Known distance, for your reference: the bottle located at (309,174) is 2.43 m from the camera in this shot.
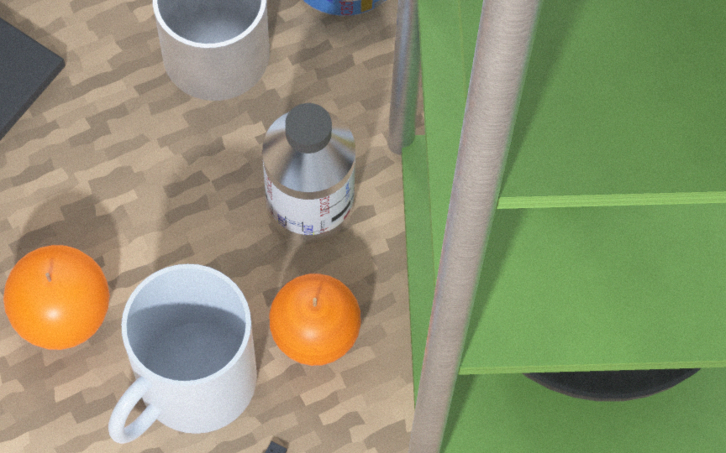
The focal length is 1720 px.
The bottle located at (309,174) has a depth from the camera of 2.43 m.
